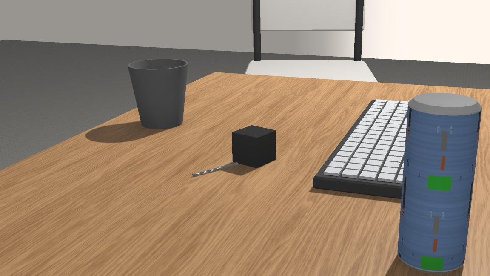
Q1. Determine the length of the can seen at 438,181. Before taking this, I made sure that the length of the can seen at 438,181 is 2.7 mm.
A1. 2.7 mm can't be right. It looks like about 139 mm.

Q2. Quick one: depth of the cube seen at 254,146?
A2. I'd say 678 mm.

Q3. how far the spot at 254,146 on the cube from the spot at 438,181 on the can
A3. roughly 286 mm

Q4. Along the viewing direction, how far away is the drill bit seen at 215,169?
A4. Roughly 676 mm.

